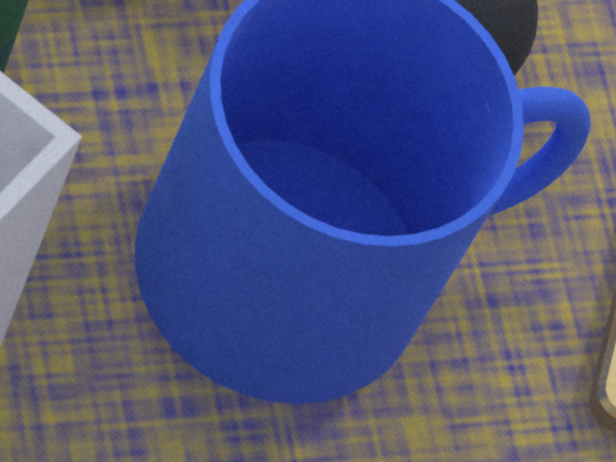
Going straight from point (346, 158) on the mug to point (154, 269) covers 0.081 meters.
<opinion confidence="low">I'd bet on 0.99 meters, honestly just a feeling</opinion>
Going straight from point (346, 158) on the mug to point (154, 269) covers 0.081 meters.
